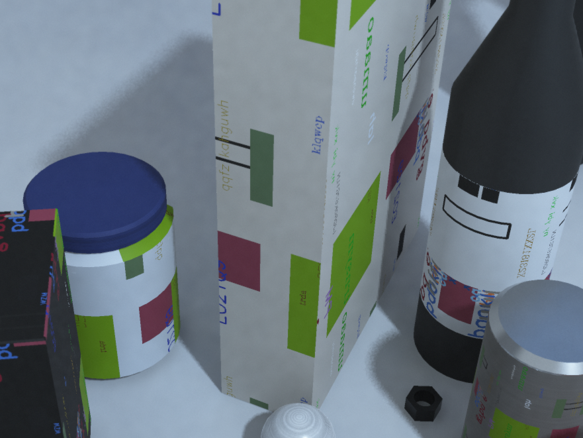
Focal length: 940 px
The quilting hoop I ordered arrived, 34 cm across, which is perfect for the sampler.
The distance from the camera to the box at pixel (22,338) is 39.4 cm.
